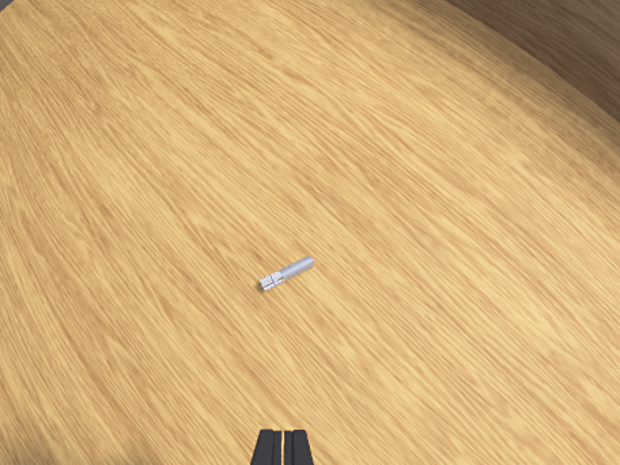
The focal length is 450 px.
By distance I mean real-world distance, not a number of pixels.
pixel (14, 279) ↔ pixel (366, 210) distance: 35 cm.
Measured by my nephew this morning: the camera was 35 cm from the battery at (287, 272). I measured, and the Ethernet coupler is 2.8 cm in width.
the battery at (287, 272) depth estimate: 35 cm.
